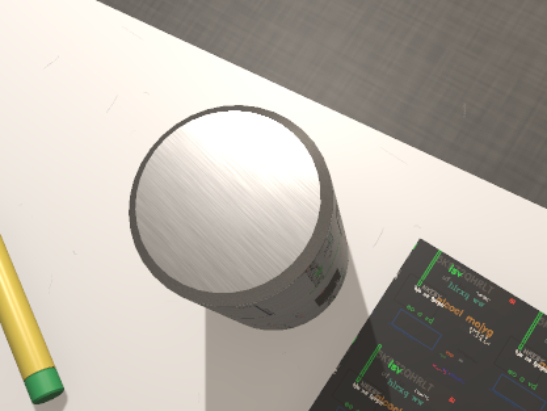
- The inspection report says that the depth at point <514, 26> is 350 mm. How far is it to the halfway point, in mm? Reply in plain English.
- It works out to 175 mm.
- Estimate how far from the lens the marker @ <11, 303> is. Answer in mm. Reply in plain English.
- 337 mm.
